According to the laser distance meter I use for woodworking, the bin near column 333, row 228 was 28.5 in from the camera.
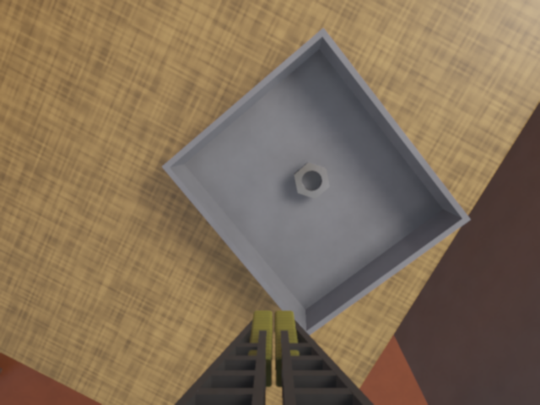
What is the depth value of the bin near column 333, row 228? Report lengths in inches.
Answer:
28.5 in
